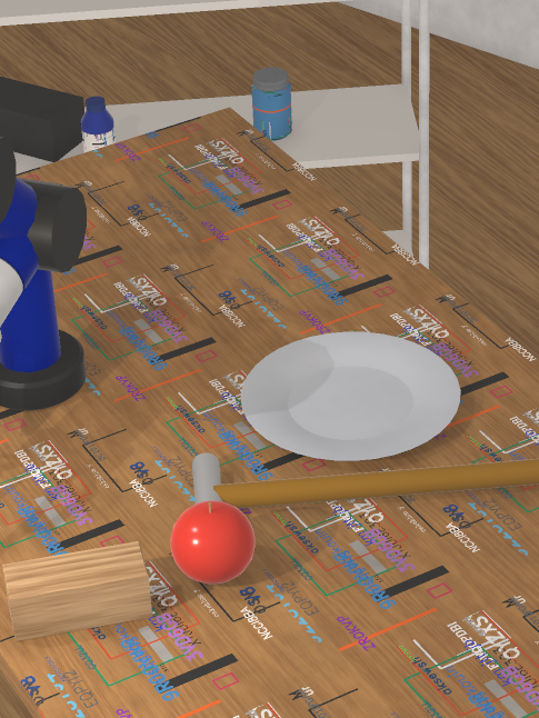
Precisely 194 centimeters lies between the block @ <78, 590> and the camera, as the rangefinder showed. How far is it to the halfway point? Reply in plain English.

That would be 97 centimeters.

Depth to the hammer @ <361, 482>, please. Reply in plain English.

Depth: 209 centimeters.

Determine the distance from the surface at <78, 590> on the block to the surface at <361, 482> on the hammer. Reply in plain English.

I get 31 centimeters.

